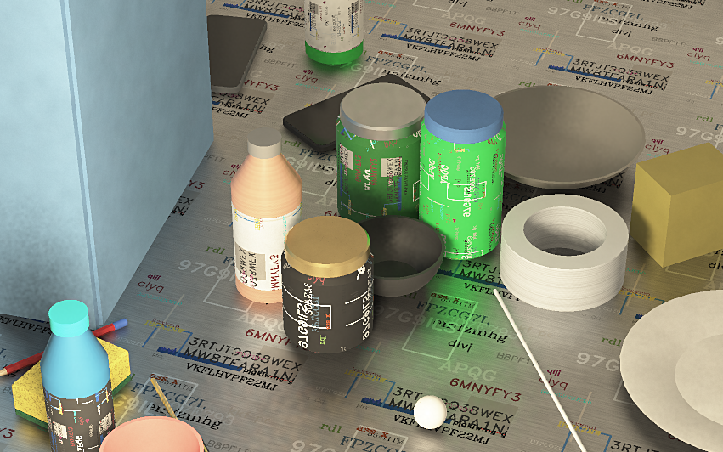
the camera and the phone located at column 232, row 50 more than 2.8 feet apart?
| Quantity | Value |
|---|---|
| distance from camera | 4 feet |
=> yes
